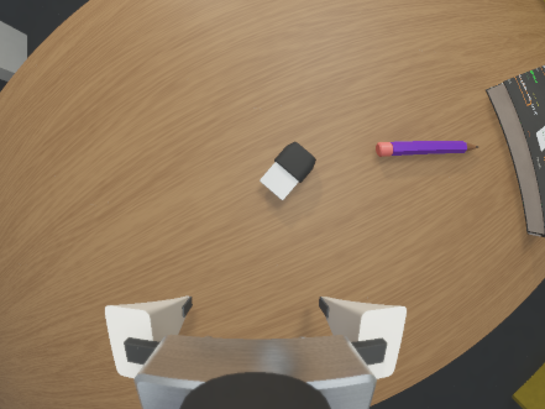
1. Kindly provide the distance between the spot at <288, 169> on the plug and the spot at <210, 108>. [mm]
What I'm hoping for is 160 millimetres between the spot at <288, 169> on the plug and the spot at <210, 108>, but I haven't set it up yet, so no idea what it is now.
74 millimetres
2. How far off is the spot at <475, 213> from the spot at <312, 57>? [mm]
187 millimetres
